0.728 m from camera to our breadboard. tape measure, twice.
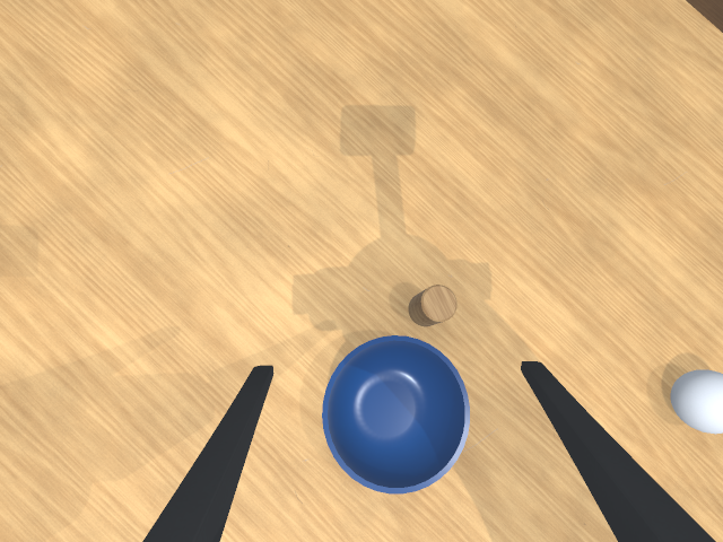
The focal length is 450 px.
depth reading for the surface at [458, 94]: 0.334 m
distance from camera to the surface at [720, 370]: 0.319 m
